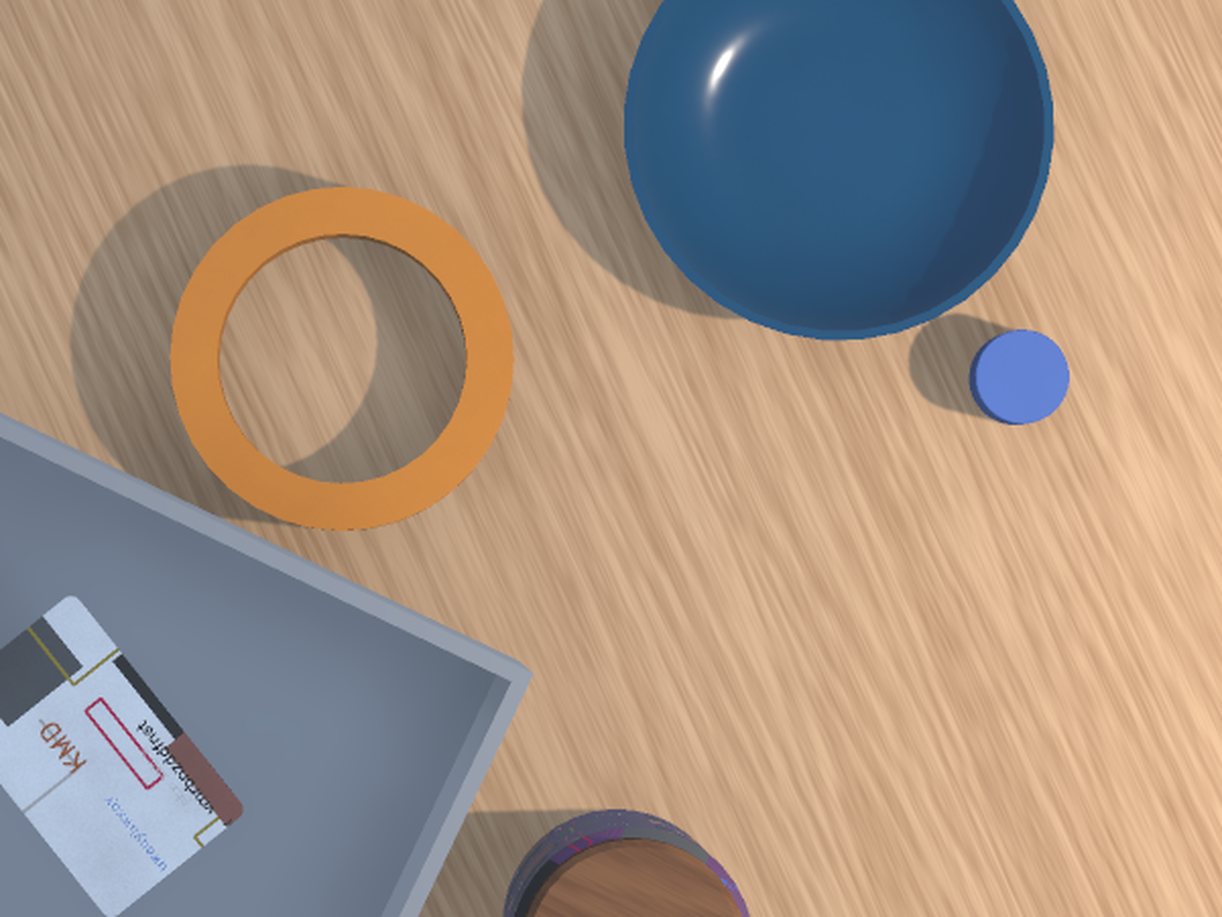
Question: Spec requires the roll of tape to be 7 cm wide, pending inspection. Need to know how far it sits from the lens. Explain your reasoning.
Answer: Real size ≈ 10.4 cm
Opposite edges: (171, 358), (513, 358)
Size in pixels = 513 − 171 = 342 px
Focal length ≈ 6200 px
Distance from the camera = focal length × real size / size in pixels = 6200 × 10.4 / 342 = 188.5 cm
